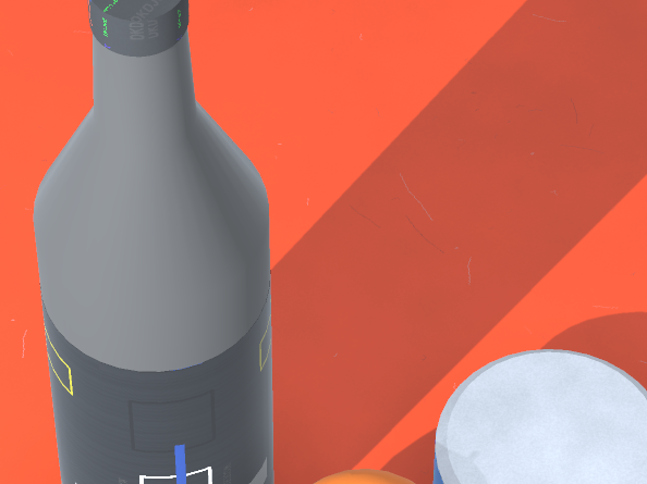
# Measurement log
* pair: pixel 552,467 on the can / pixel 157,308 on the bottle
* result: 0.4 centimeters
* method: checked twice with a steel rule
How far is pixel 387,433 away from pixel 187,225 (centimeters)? 22.9 centimeters
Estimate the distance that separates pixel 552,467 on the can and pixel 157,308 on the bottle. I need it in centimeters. It looks closer to 20.5 centimeters, so I'd double-check that 0.4 centimeters.
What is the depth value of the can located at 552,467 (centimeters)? 127.5 centimeters
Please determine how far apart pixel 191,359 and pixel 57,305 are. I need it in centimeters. 4.7 centimeters
